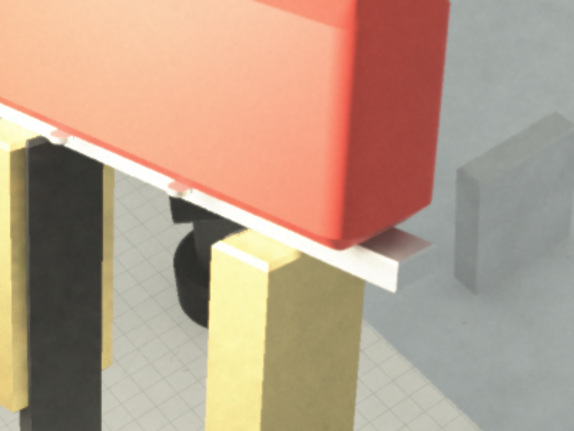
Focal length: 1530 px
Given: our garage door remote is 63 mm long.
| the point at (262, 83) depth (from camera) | 264 mm |
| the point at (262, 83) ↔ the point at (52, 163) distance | 80 mm |
